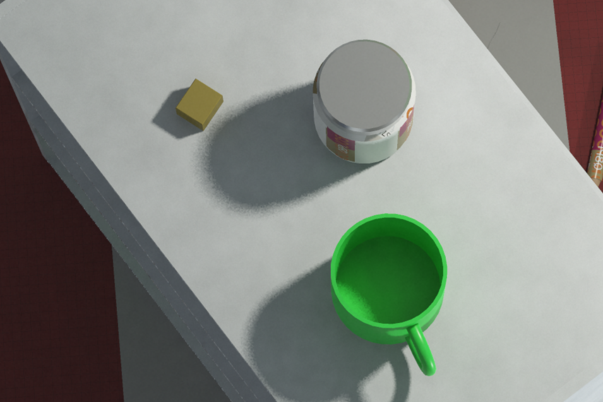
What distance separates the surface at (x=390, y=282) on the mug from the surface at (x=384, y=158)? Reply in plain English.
The distance is about 0.1 metres.
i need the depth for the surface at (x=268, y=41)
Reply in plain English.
It's roughly 2.37 metres from the lens.
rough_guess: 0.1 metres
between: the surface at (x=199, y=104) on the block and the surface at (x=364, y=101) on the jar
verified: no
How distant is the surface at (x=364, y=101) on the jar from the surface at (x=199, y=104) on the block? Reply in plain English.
It's about 0.15 metres.
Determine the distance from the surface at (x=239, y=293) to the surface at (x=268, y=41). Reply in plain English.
Somewhere around 0.2 metres.
